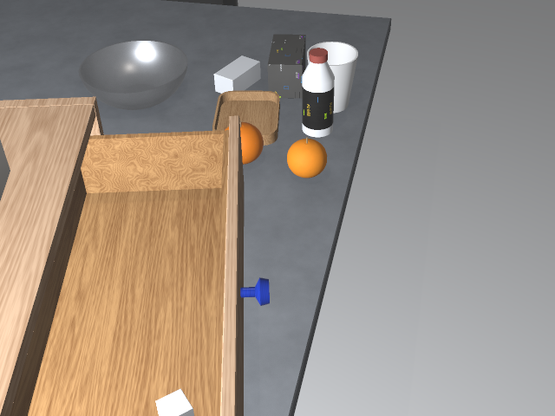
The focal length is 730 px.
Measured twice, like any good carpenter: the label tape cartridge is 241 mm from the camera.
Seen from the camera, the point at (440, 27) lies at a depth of 2988 mm.
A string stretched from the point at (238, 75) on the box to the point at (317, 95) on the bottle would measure 210 mm.
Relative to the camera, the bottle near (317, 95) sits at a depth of 1202 mm.
